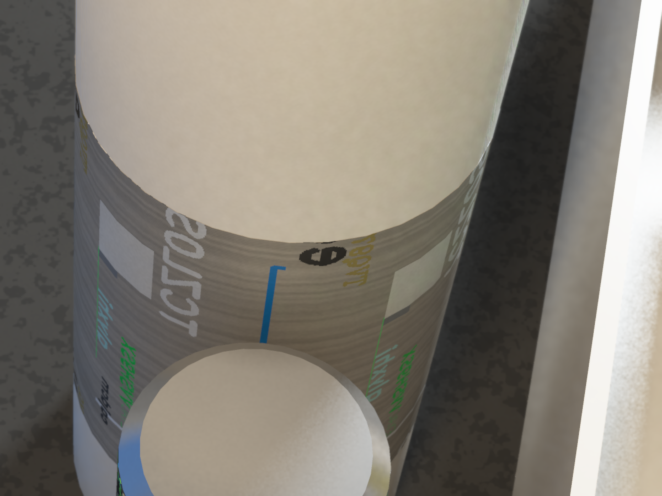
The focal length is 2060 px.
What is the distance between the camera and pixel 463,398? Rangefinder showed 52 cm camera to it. 52 cm
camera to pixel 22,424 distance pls 50.2 cm
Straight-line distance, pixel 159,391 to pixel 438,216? 6.1 cm
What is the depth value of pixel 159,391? 36.9 cm
